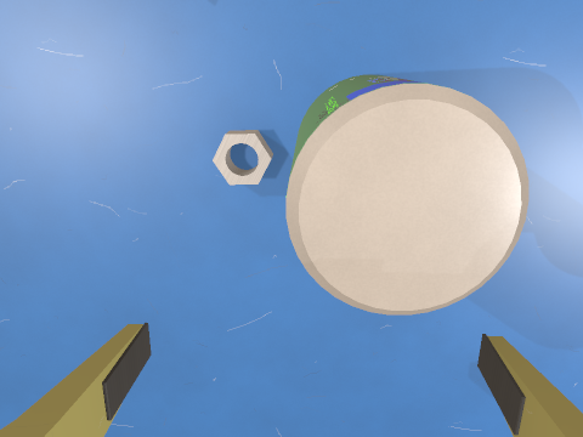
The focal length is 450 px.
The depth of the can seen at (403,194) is 13.1 cm.
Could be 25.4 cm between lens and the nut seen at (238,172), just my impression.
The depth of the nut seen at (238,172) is 23.5 cm.
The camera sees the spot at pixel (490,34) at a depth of 21.6 cm.
